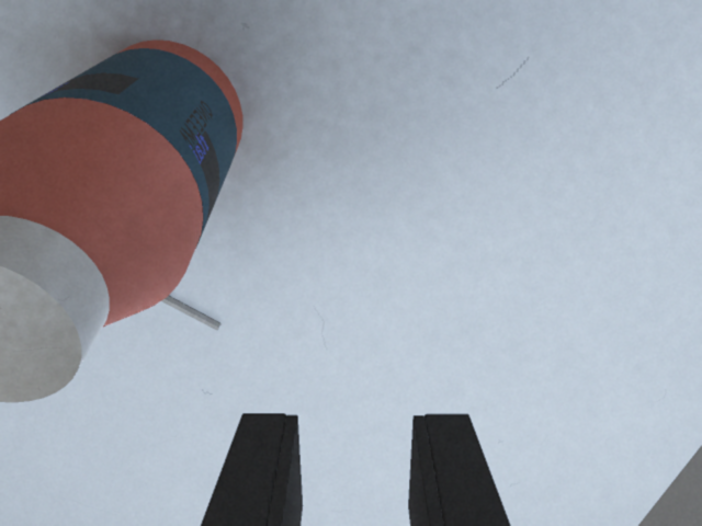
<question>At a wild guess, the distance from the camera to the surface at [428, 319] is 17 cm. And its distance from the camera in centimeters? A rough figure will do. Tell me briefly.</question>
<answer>24 cm or so.</answer>
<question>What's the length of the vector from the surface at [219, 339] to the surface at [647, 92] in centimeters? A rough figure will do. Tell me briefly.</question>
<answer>Somewhere around 20 cm.</answer>
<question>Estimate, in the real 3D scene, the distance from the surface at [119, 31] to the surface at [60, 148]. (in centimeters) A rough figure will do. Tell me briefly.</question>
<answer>My estimate is 9 cm.</answer>
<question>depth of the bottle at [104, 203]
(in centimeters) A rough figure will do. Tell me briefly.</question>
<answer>It's about 10 cm away.</answer>
